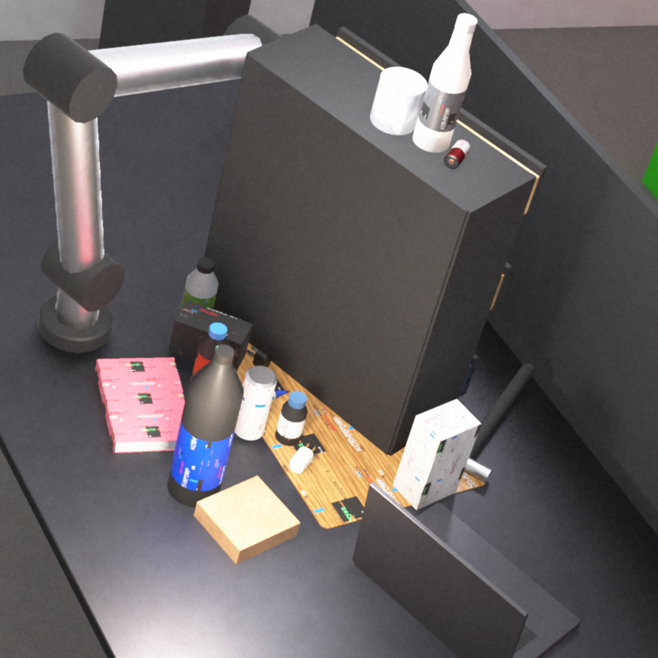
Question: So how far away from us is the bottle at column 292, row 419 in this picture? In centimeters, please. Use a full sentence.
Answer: The range from the camera to the bottle at column 292, row 419 is 303 centimetres.

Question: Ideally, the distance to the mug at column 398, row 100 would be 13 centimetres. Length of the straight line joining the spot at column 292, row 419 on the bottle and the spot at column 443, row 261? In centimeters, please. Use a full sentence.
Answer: Taking depth into account, the spot at column 292, row 419 on the bottle and the spot at column 443, row 261 are 41 centimetres apart.

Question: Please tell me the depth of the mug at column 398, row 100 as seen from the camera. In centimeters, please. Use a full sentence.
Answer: The camera sees the mug at column 398, row 100 at a depth of 282 centimetres.

